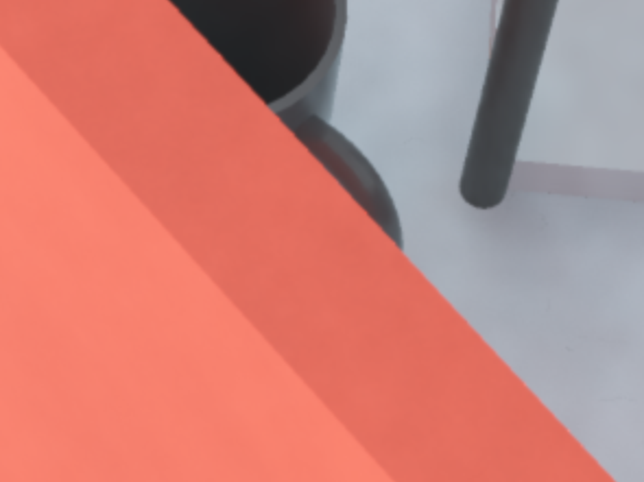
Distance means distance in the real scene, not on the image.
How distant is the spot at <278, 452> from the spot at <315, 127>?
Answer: I get 447 millimetres.
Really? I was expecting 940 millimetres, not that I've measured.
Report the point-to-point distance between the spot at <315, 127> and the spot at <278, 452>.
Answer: 447 millimetres or so.
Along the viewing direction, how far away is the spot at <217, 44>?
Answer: Somewhere near 928 millimetres.
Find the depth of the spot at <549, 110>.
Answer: 940 millimetres, roughly.
